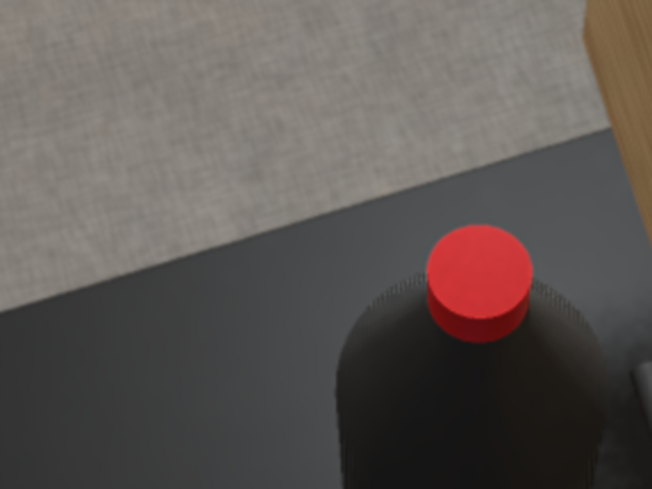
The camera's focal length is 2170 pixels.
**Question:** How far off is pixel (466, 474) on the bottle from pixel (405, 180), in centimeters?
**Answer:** 132.8 cm.

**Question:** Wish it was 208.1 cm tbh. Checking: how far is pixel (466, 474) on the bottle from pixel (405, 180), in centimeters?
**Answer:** 132.8 cm.

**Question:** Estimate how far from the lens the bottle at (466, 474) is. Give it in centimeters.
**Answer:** 66.4 cm.

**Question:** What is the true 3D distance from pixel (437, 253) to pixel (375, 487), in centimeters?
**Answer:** 9.8 cm.

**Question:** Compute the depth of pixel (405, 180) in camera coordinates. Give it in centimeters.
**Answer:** 198.5 cm.

